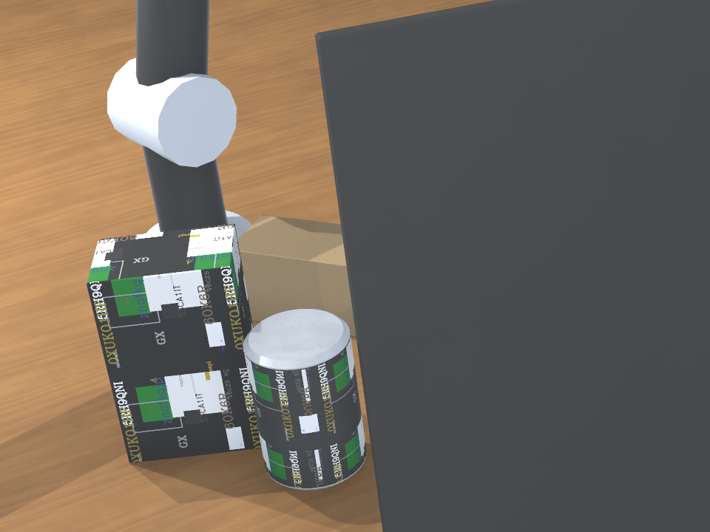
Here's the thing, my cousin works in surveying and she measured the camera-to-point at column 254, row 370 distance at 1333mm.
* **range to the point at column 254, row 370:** 1333mm
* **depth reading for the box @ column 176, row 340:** 1386mm
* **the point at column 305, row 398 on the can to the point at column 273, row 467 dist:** 98mm
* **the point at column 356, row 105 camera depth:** 793mm
